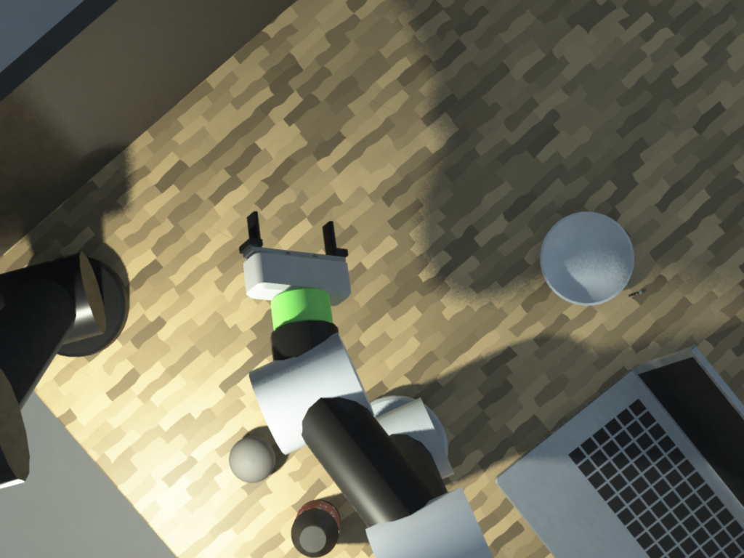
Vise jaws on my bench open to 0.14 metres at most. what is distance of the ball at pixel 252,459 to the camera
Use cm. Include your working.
Actual size ≈ 5.5 cm
Edge pixels: (229, 459), (275, 459)
Apparent size = 275 − 229 = 46 px
Focal length ≈ 1570 px
Distance from the camera = focal length × actual size ÷ apparent size = 1570 × 5.5 ÷ 46 = 187.7 cm
